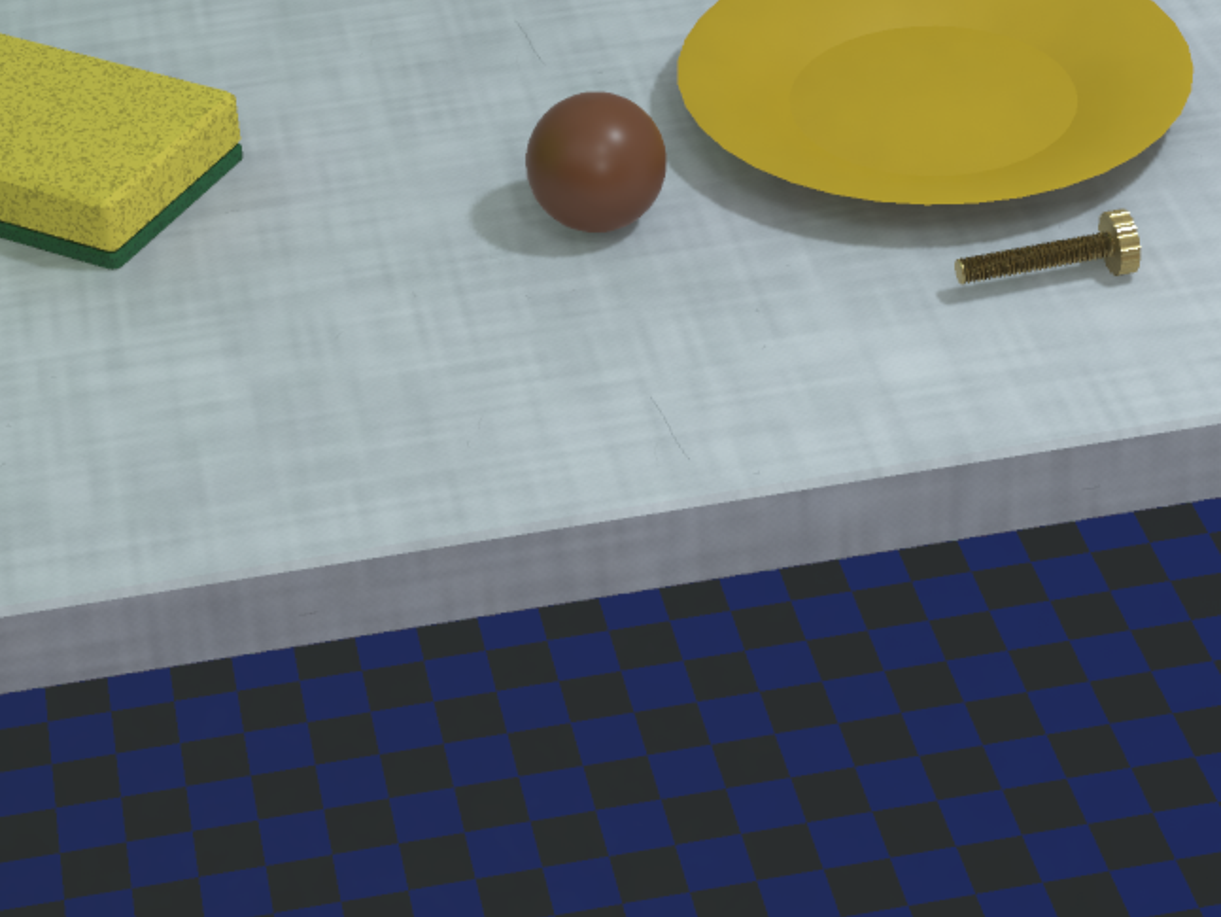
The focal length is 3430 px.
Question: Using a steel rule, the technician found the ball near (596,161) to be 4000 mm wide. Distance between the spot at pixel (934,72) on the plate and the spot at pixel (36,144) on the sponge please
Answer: About 287 mm.

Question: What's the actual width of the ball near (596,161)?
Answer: 4000 mm can't be right. It looks like about 41 mm.

